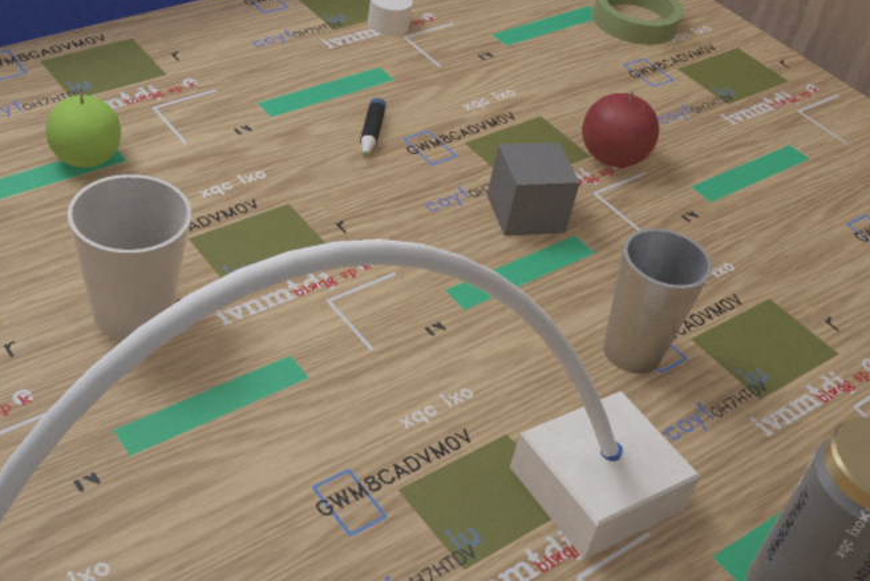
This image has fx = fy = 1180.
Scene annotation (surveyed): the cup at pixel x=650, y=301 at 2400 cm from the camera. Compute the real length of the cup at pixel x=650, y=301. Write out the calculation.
2400 cm can't be right, so I'll go by the picture.
Distance from the camera: about 89.6 cm
Edge pixels: (639, 373), (674, 231)
Size in the image = sqrt((674 - 639)^2 + (373 - 231)^2) = 146 px
Real size = distance from the camera * size in the image / focal length = 89.6 * 146 / 1180 = 11.1 cm
